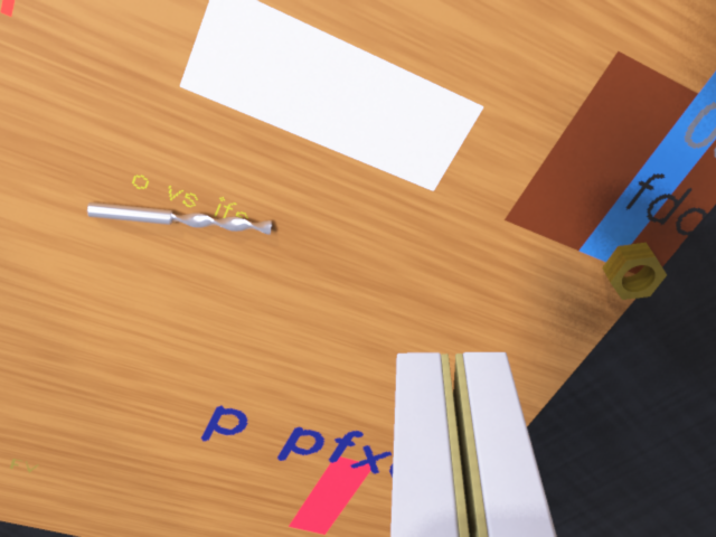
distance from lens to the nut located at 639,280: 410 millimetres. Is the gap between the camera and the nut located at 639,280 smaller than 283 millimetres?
nope
